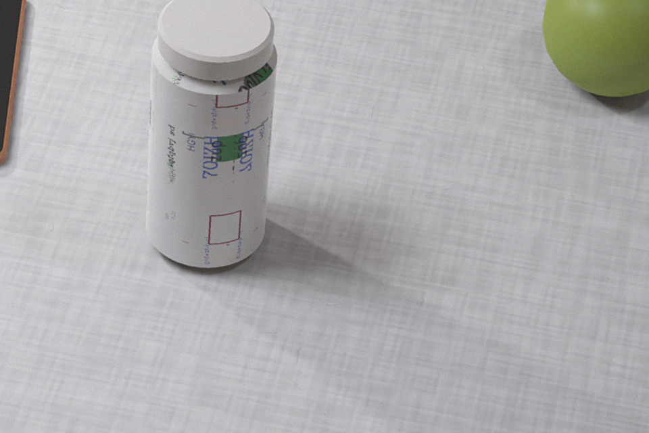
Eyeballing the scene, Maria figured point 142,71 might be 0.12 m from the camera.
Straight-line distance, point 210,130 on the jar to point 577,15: 0.26 m.
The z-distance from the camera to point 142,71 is 1.47 m.
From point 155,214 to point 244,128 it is 0.08 m.
